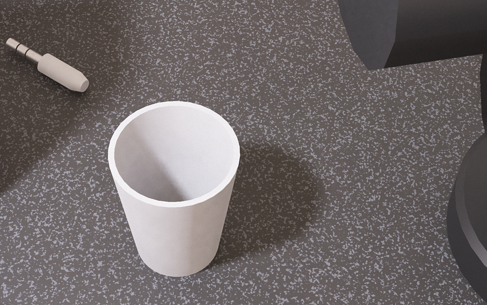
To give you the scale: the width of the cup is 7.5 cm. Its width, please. 7.5 cm
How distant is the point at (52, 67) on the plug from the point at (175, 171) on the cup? 15.1 cm
